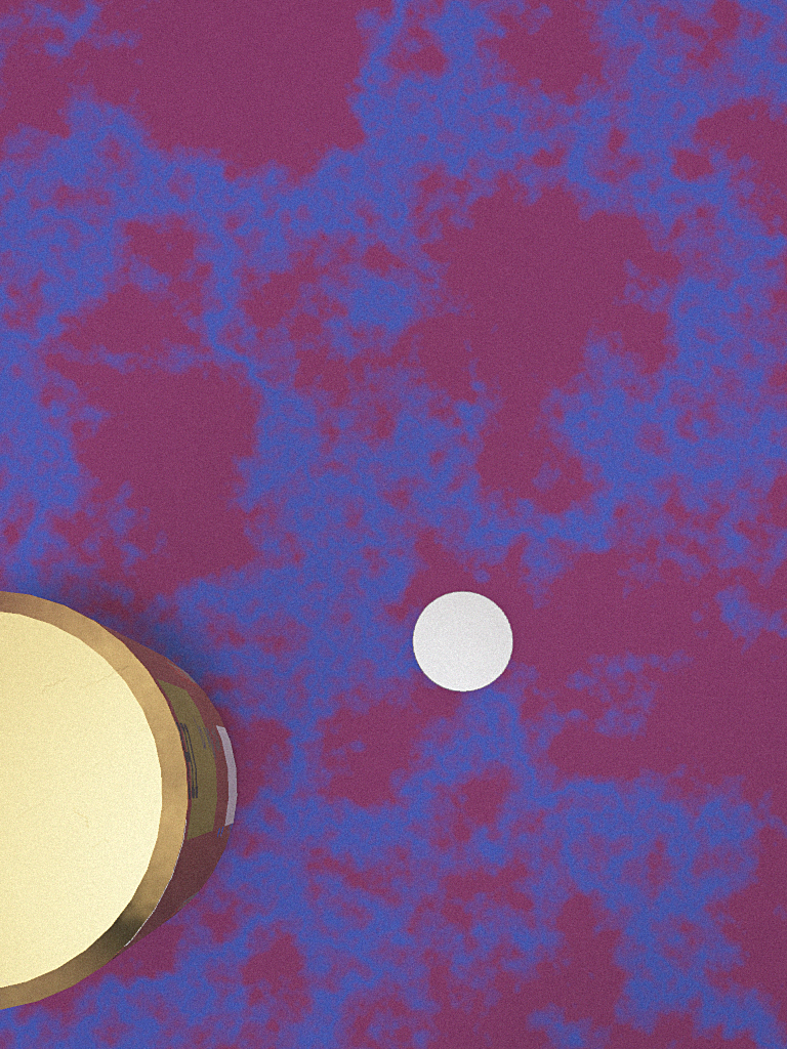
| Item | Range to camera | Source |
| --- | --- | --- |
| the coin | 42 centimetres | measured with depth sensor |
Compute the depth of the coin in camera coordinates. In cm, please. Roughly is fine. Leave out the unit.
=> 42
